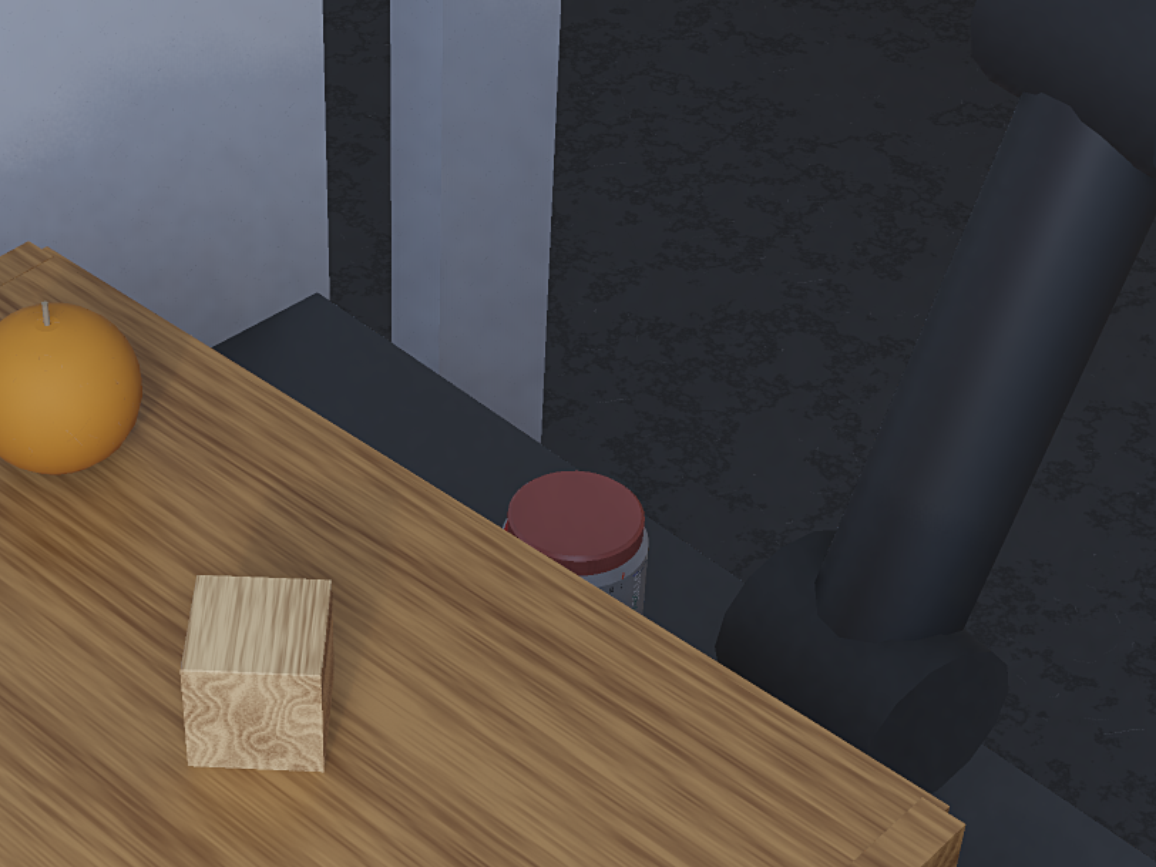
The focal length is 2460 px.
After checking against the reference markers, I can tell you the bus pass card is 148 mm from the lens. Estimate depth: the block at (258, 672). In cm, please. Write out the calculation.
Actual size ≈ 5.2 cm
Opposite edges: (181, 670), (333, 676)
Size in the image = √((333 − 181)² + (676 − 670)²) = 152 px
Distance from the camera = focal length × actual size / size in the image = 2460 × 5.2 / 152 = 84.2 cm
